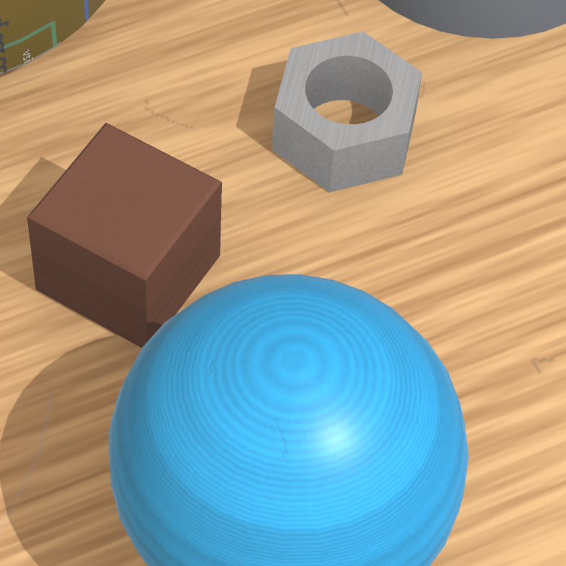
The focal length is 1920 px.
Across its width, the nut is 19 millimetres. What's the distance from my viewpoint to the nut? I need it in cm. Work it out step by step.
Real size = 1.9 cm (from the question)
Edge pixels: (277, 96), (412, 126)
Size in pixels = √((412 − 277)² + (126 − 96)²) = 138 px
Depth = focal length × real size / size in pixels = 1920 × 1.9 / 138 = 26.4 cm
